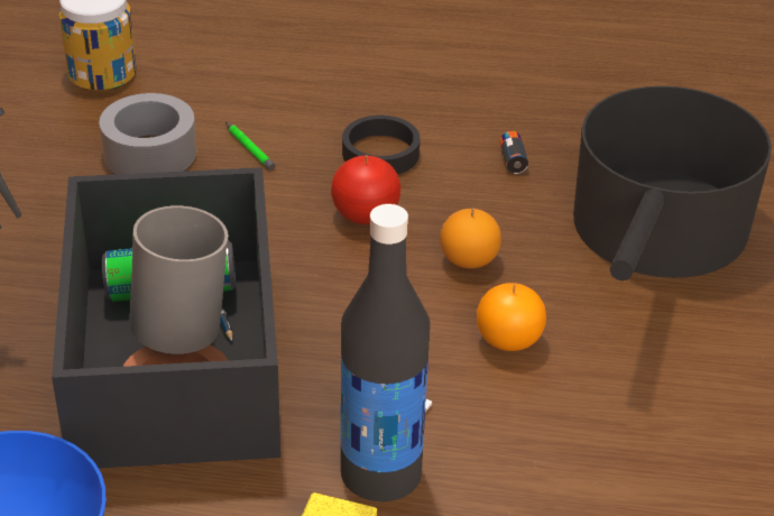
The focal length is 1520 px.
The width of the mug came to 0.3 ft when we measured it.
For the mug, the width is 0.3 ft.
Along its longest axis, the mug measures 0.5 ft.
